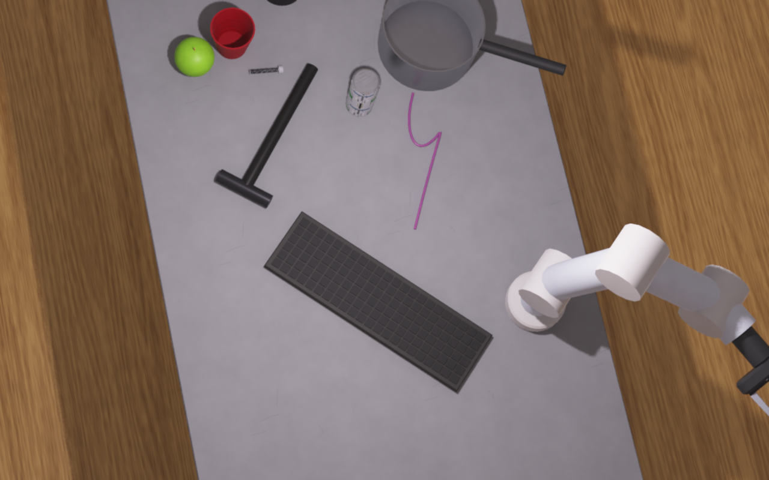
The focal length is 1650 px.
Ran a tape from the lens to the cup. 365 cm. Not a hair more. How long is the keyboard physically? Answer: The span of the keyboard along its longest direction is 49 cm.
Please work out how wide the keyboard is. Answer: Measured across, the keyboard comes to 15 cm.
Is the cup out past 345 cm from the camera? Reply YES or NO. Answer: YES
